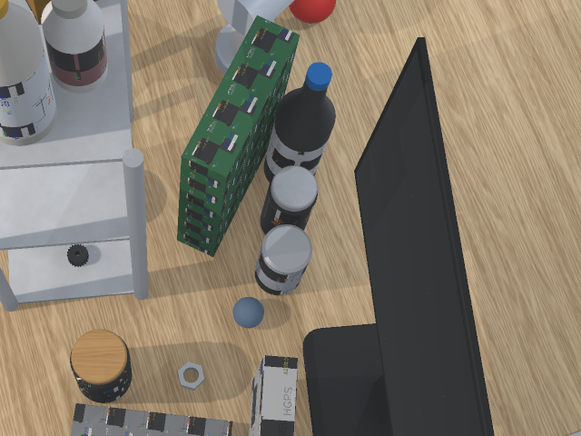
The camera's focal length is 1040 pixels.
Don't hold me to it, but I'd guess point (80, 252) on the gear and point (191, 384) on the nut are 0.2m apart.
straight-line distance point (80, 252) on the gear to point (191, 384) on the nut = 0.234m
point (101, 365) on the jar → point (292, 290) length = 0.31m
